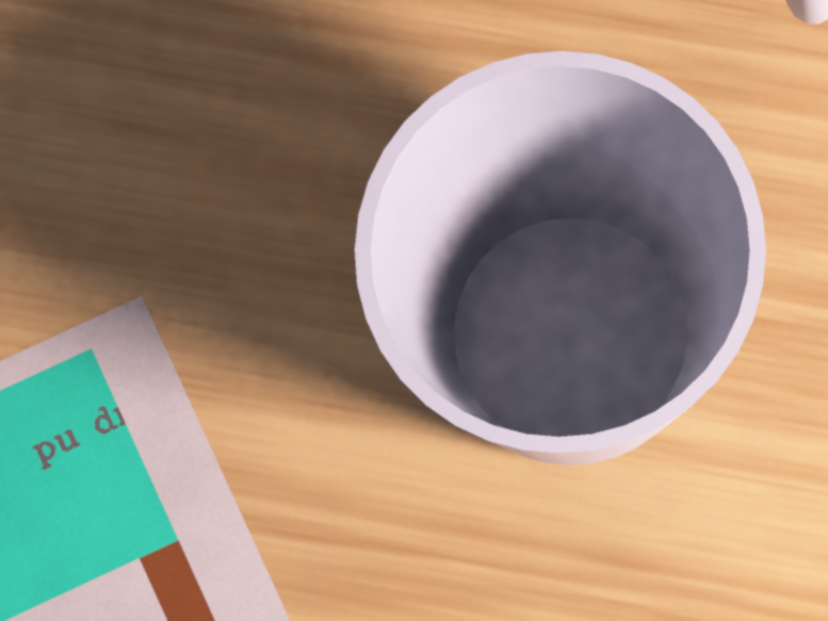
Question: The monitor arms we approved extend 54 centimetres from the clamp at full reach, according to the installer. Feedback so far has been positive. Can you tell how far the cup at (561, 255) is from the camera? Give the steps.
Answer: Real size: about 7.7 cm
Endpoints: (416, 395), (703, 109)
Size in the image = sqrt((703 - 416)^2 + (395 - 109)^2) = 405 px
Focal length: about 4450 px
Depth = focal length * real size / size in the image = 4450 * 7.7 / 405 = 84.6 cm
